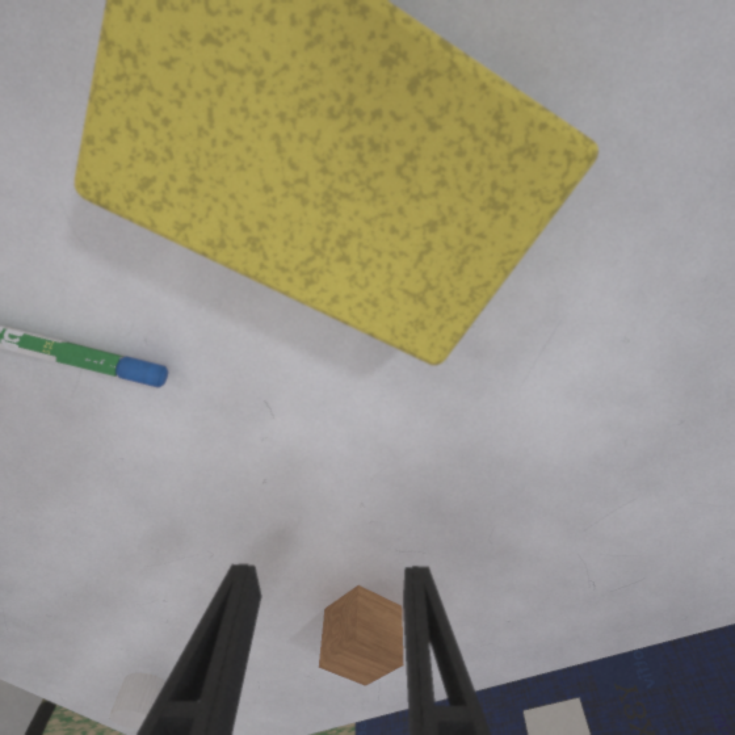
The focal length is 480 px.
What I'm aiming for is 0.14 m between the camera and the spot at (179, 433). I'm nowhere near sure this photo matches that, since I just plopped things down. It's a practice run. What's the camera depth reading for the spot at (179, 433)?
0.166 m
